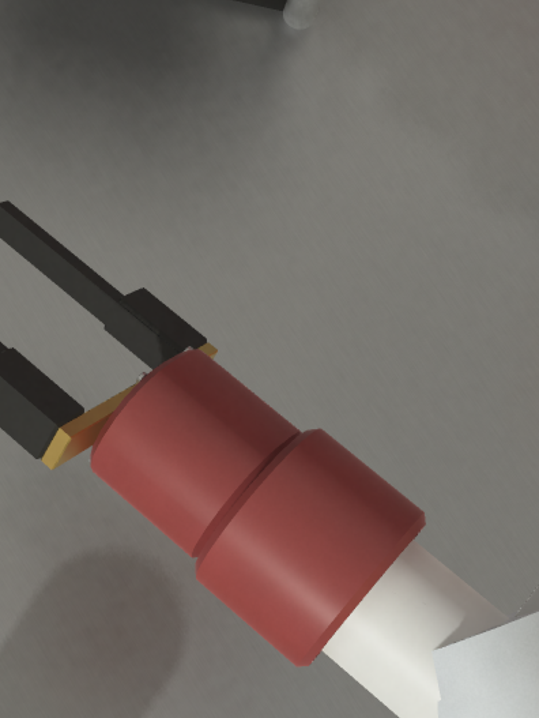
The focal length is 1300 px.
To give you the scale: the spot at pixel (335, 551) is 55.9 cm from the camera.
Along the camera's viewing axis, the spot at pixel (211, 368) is 61.3 cm out.
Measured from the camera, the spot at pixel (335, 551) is 55.9 cm away.
